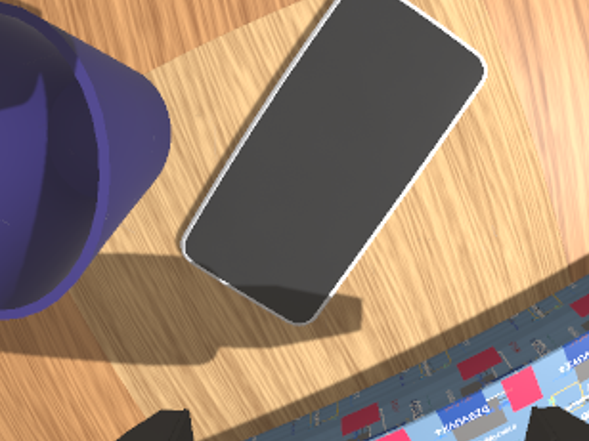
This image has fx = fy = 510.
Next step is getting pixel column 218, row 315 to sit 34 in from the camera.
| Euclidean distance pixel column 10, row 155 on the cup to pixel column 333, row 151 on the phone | 5.3 in |
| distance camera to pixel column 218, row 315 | 9.1 in |
